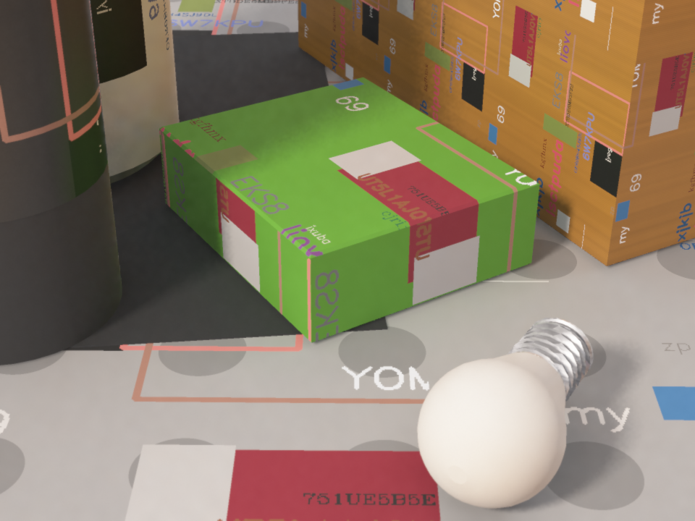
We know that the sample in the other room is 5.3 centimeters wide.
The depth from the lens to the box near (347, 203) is 30.6 centimeters.
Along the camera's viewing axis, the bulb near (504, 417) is 23 centimeters out.
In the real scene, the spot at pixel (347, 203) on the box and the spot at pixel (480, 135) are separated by 8.1 centimeters, point to point.
